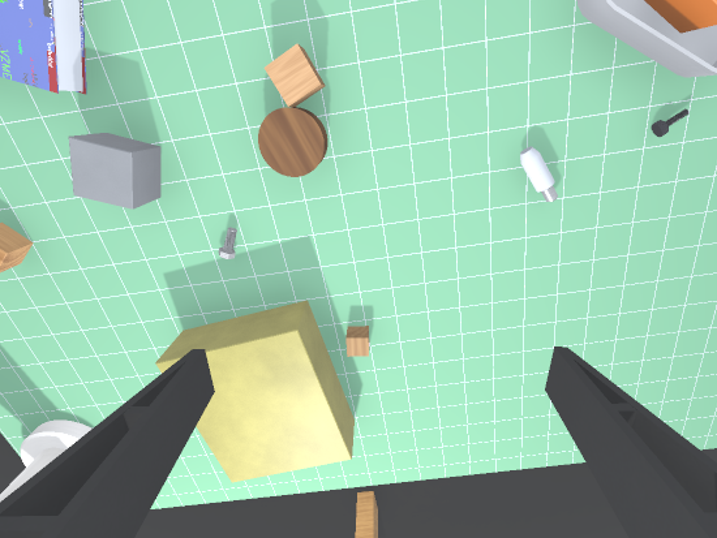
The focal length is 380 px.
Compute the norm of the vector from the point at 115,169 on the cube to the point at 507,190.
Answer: It's about 30.1 centimetres.
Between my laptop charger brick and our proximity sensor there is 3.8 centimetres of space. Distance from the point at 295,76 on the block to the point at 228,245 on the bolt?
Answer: Looks like 14.8 centimetres.
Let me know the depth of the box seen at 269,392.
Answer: I'd say 34.2 centimetres.
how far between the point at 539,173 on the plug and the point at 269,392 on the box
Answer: Just about 29.6 centimetres.
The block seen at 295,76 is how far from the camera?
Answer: 26.6 centimetres from the camera.
